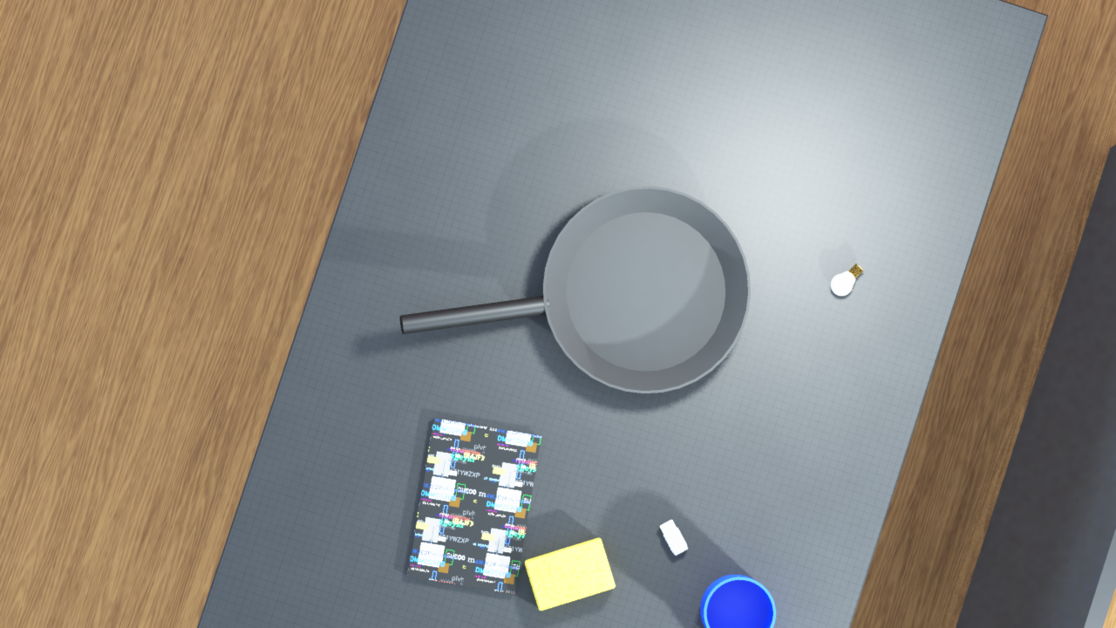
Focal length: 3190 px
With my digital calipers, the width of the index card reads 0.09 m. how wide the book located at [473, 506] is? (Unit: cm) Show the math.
Distance from the camera: about 370.2 cm
Edges: (420, 496), (527, 515)
Size in the image = sqrt((527 - 420)^2 + (515 - 496)^2) = 109 px
True size = distance from the camera * size in the image / focal length = 370.2 * 109 / 3190 = 12.6 cm
